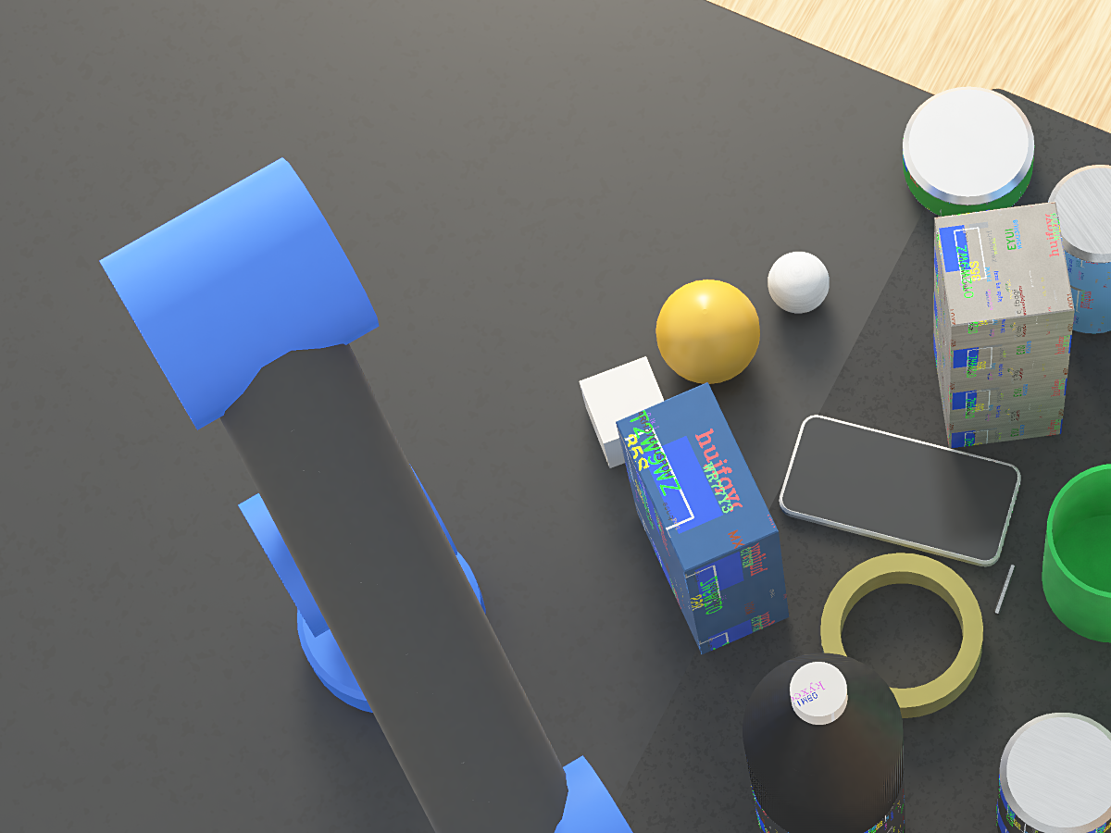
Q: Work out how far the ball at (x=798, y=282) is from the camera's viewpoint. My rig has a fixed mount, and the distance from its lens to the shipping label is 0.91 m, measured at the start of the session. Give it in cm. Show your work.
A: True size ≈ 3.9 cm
Opposite edges: (767, 282), (829, 282)
Size in the image = 829 − 767 = 62 px
Focal length ≈ 3330 px
Depth = focal length × true size / size in the image = 3330 × 3.9 / 62 = 209.5 cm
